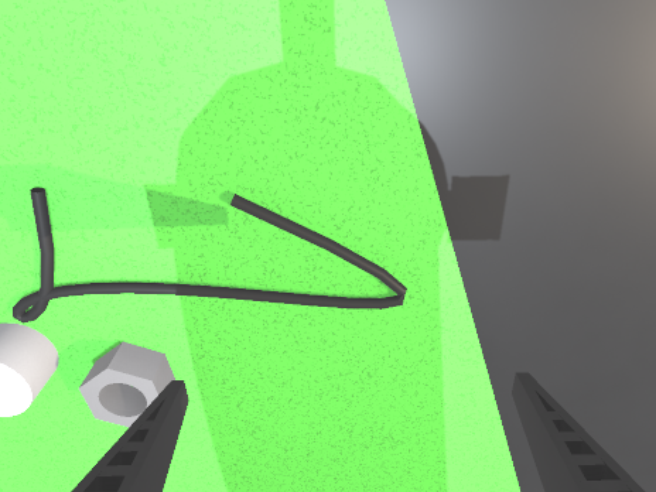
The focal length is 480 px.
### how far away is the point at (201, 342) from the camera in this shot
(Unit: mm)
Around 217 mm

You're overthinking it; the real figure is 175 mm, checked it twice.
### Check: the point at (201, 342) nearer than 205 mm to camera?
Yep

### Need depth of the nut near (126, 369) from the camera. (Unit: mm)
Around 166 mm

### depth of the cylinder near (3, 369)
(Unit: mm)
Around 160 mm

